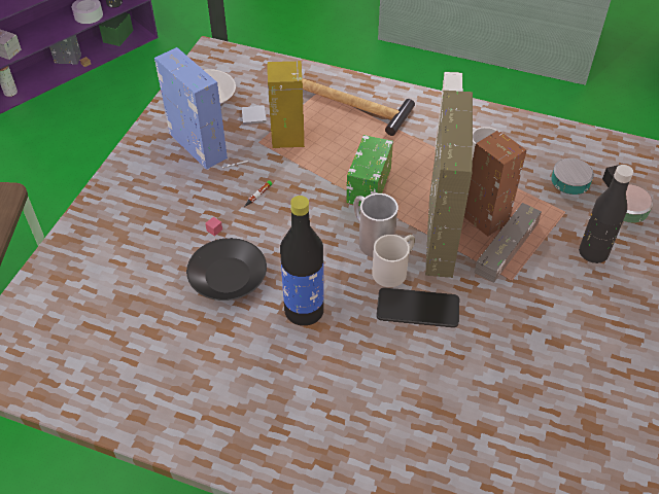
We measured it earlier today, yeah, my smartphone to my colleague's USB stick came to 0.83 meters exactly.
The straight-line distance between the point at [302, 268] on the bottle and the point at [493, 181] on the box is 0.43 meters.
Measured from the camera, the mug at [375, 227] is 1.6 meters away.
